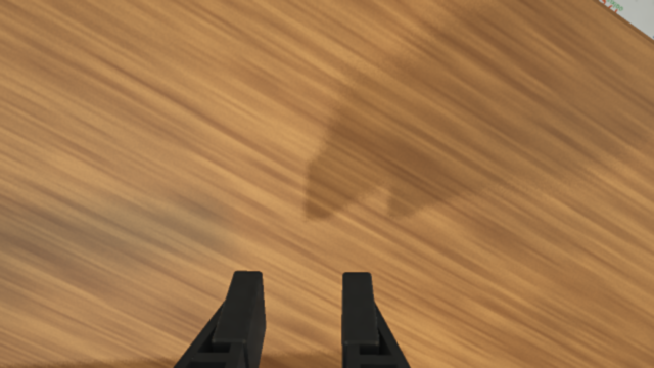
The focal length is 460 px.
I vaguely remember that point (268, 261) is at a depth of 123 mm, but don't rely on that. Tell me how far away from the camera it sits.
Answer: 164 mm
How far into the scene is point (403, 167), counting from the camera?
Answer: 157 mm
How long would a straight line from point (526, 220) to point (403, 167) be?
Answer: 49 mm
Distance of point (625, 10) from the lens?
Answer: 903 mm
